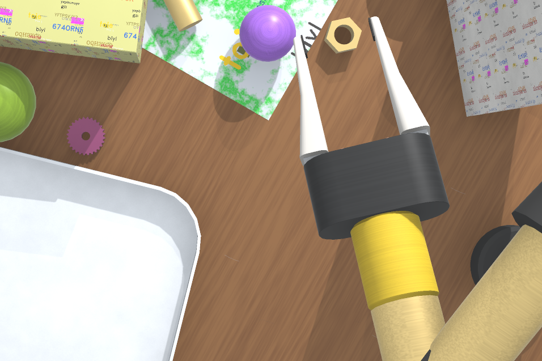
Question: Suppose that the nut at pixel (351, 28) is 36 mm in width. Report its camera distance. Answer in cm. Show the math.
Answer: Real span = 3.6 cm, as given
Endpoints: (330, 46), (355, 23)
Apparent span = sqrt((355 - 330)^2 + (46 - 23)^2) = 34 px
Focal length ≈ 1030 px
Depth = focal length * real span / apparent span = 1030 * 3.6 / 34 = 109.1 cm
